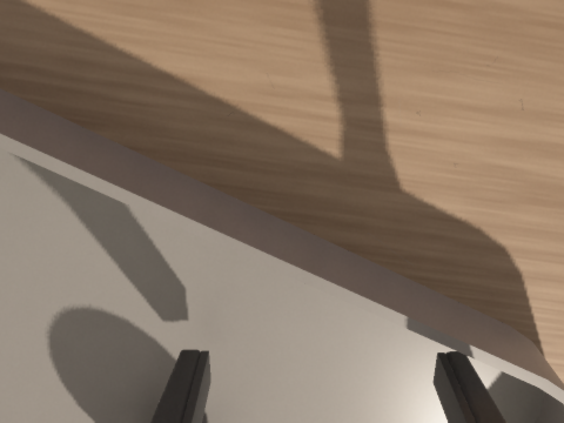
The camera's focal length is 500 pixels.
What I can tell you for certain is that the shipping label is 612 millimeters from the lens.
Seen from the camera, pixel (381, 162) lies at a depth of 144 millimeters.
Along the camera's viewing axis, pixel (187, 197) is 133 millimeters out.
